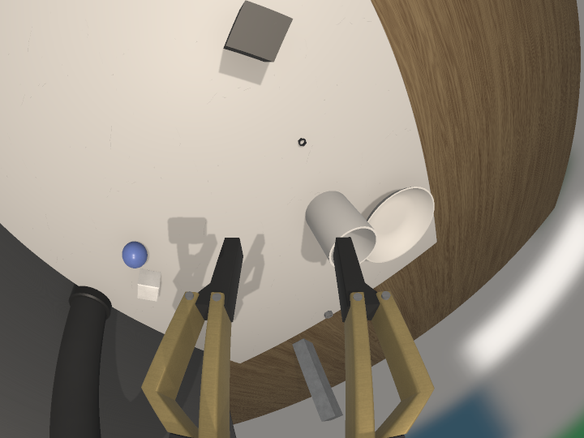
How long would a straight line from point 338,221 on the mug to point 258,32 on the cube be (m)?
Around 0.245 m.

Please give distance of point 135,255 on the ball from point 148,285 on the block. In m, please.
Around 0.065 m.

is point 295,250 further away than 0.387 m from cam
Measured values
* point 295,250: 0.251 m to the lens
No.

